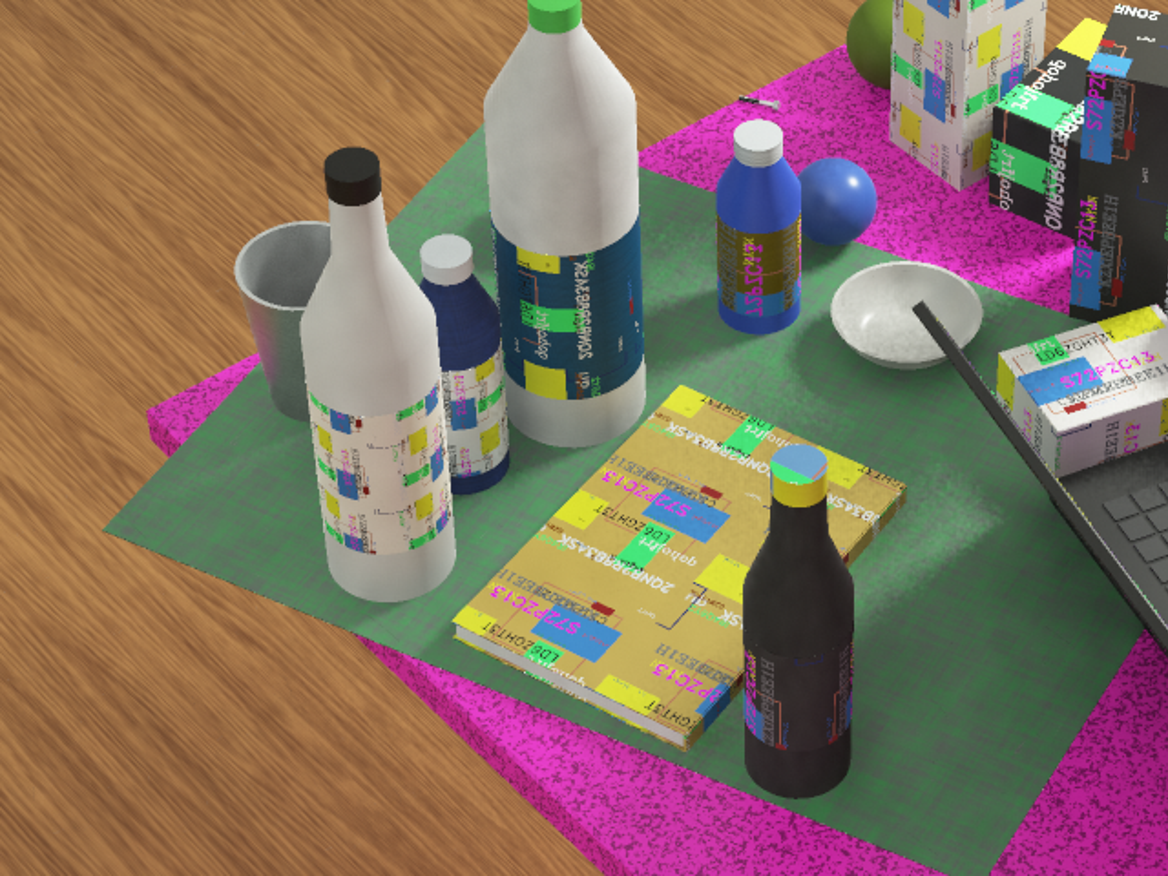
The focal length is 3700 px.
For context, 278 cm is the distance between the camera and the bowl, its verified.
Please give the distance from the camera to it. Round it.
278 cm
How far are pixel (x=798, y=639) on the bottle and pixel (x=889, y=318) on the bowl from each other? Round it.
50 cm
